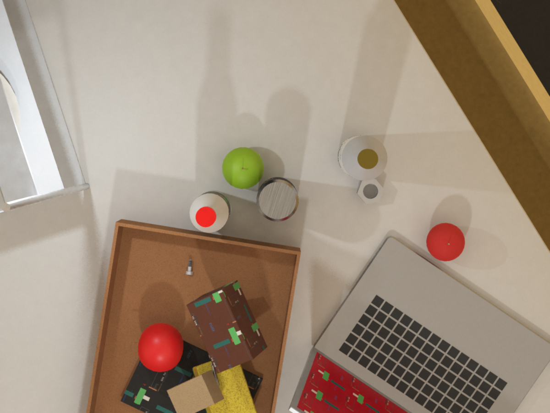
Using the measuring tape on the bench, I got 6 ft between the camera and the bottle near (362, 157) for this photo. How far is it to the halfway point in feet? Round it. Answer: 3
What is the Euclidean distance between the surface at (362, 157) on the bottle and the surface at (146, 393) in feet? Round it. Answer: 2
